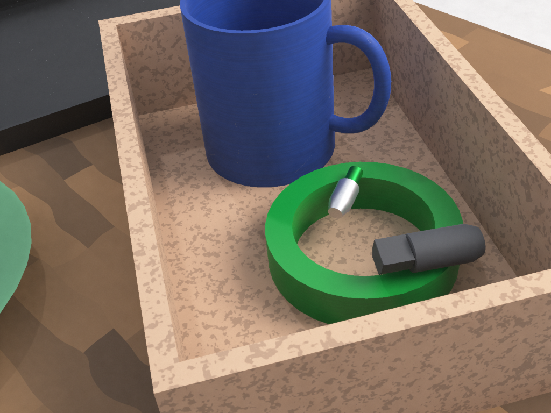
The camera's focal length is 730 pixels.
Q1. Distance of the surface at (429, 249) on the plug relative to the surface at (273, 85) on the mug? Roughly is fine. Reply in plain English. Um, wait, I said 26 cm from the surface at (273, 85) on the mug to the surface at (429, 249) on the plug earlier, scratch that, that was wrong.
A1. Approximately 13 cm.

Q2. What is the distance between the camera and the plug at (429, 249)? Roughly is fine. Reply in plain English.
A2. Depth: 35 cm.

